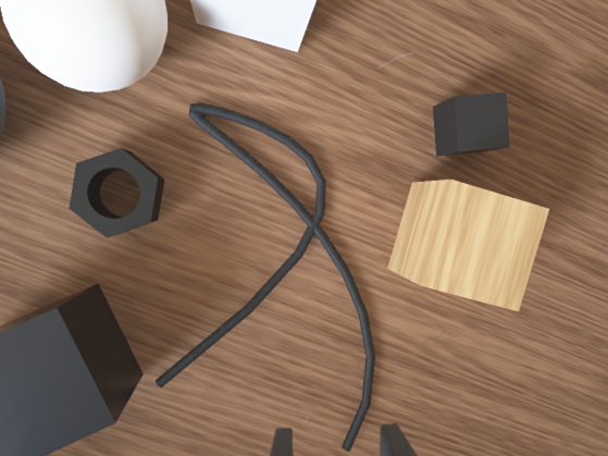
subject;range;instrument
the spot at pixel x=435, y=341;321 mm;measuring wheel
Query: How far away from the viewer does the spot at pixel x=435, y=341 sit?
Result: 321 mm.
